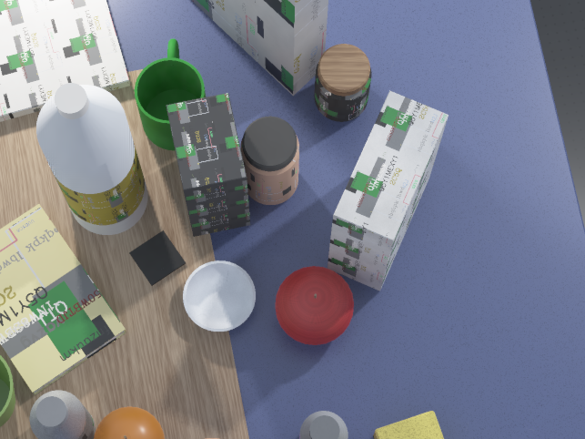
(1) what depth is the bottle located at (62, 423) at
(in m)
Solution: about 1.46 metres
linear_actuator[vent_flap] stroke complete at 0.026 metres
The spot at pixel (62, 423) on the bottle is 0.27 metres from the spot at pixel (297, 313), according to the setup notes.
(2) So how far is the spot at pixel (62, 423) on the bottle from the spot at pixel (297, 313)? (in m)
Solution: 0.27 metres
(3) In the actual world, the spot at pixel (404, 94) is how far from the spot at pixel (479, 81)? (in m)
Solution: about 0.09 metres
